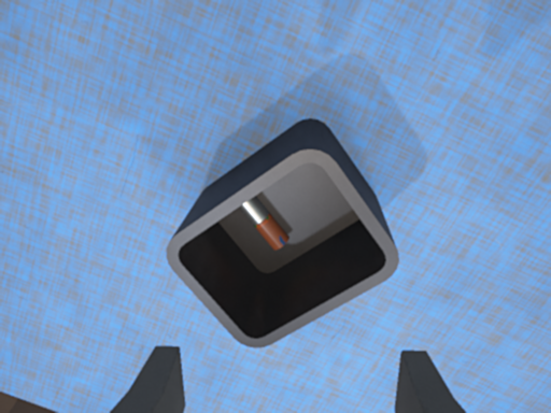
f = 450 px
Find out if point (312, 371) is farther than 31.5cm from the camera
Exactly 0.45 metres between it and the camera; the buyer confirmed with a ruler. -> yep
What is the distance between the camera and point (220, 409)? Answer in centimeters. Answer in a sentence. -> It's 47.8cm away.
